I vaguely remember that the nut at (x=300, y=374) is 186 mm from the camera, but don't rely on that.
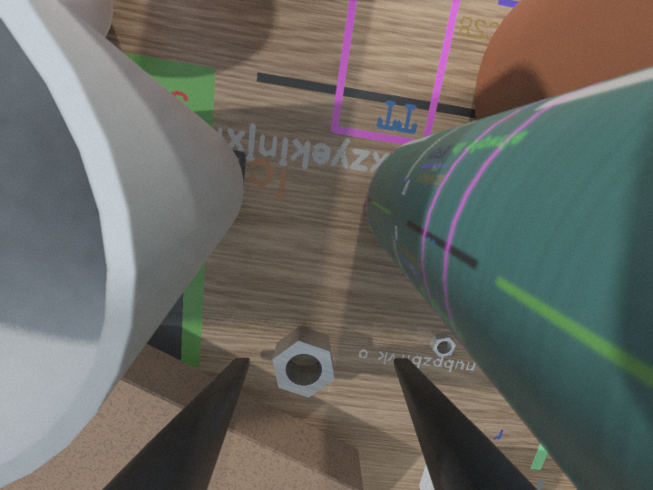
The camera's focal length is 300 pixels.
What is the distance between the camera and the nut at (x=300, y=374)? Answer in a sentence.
The nut at (x=300, y=374) is at a depth of 144 mm.
